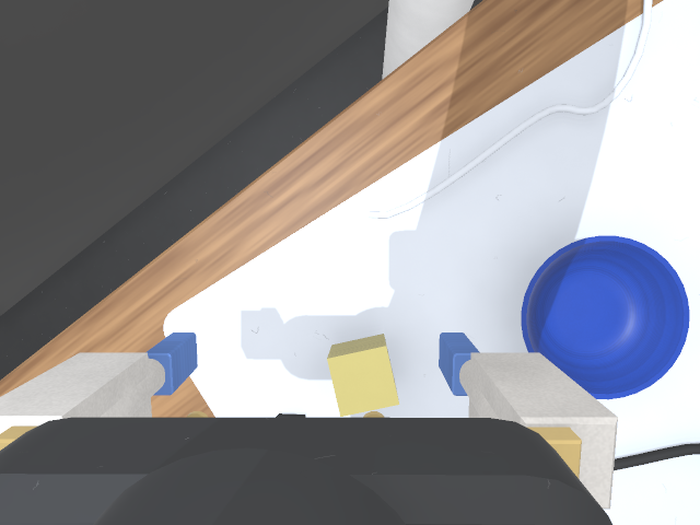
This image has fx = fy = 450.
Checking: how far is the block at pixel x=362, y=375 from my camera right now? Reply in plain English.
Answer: 241 millimeters or so.
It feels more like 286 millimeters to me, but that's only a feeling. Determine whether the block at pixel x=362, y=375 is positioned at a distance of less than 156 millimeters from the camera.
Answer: No.
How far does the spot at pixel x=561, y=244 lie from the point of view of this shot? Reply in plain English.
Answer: I'd say 266 millimeters.
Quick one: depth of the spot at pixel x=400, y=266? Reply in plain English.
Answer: Depth: 270 millimeters.
